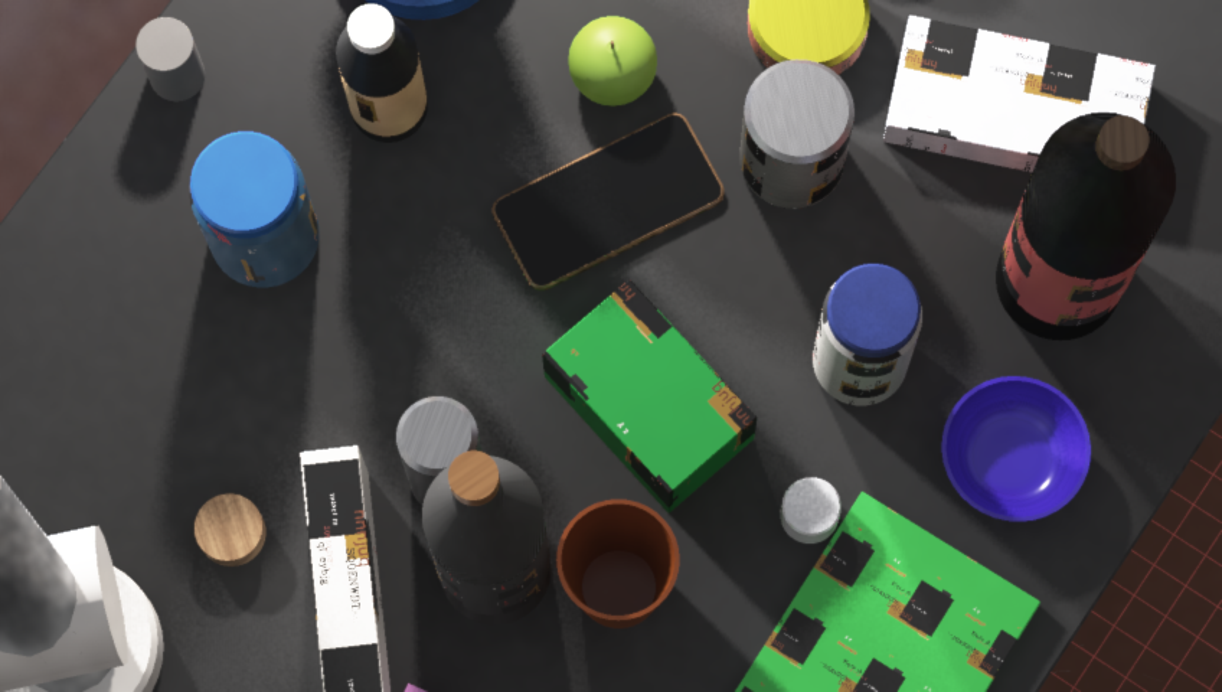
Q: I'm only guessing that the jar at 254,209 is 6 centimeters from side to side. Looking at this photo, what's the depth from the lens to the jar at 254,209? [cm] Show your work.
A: Physical span ≈ 7.5 cm
Edge pixels: (200, 227), (308, 191)
Span in the image = √((308 - 200)² + (227 - 191)²) = 114 px
Focal length ≈ 3210 px
Depth = focal length · physical span / span in the image = 3210 · 7.5 / 114 = 211.2 cm
